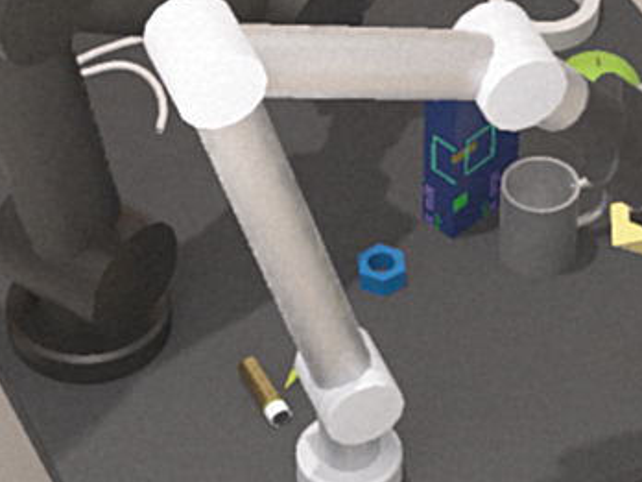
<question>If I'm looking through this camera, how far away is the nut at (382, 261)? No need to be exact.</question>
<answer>2.7 meters</answer>
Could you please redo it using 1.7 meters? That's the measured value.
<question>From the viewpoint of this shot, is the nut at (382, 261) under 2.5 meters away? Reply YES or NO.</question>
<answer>YES</answer>
